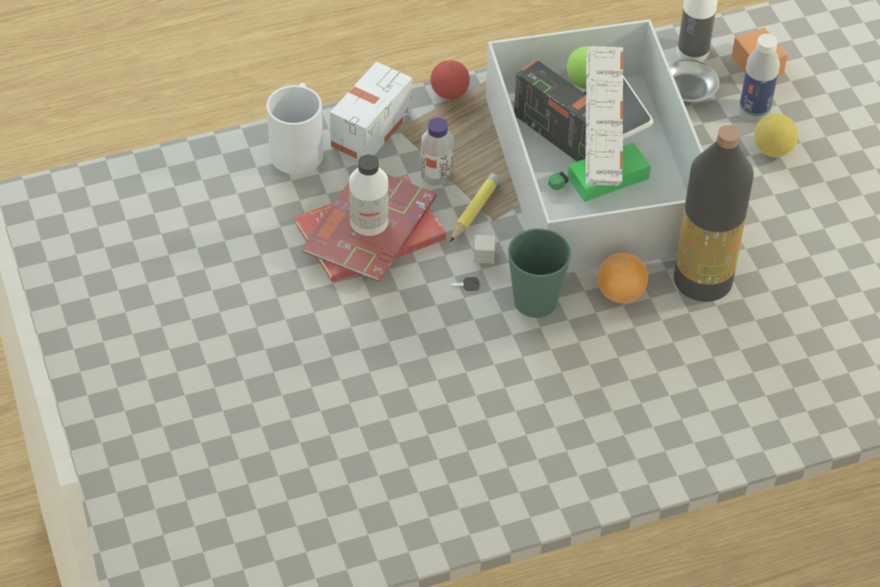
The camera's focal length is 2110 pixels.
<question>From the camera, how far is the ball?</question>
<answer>10.6 feet.</answer>
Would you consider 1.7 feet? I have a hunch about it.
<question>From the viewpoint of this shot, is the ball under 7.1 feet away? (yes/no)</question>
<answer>No.</answer>
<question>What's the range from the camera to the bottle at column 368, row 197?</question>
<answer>10.1 feet.</answer>
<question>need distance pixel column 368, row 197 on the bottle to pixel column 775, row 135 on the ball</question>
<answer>2.1 feet.</answer>
